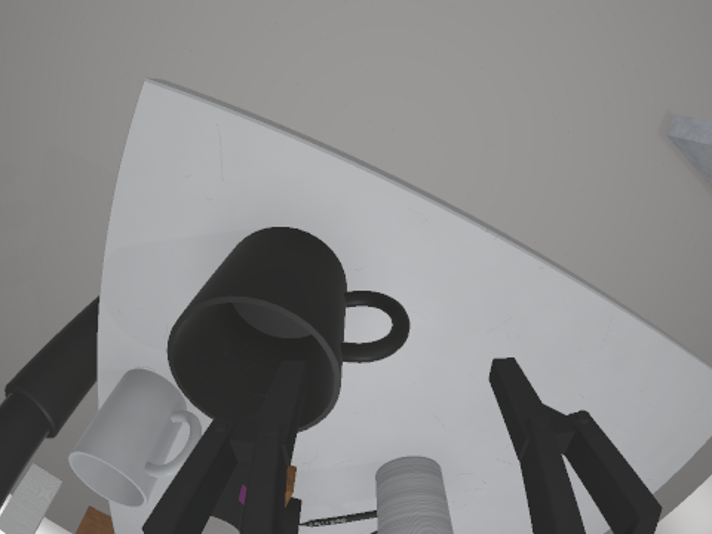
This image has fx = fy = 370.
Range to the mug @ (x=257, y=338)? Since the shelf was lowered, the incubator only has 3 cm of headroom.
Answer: ~26 cm
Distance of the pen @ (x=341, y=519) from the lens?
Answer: ~37 cm
